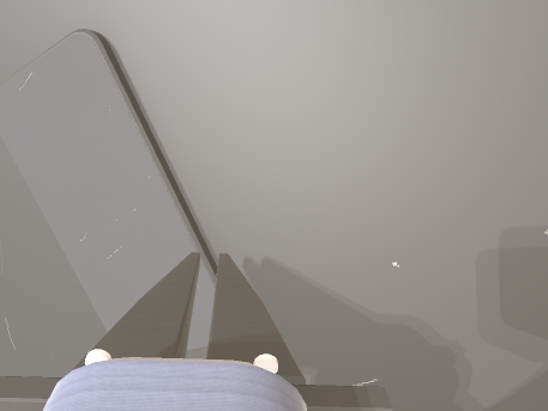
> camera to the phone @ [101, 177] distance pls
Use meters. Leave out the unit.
0.162
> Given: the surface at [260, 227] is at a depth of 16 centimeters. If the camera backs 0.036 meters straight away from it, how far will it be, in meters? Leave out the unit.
0.196
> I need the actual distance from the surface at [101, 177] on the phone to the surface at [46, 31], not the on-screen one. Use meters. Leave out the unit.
0.071
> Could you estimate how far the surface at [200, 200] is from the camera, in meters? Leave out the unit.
0.162
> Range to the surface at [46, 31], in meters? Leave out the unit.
0.15
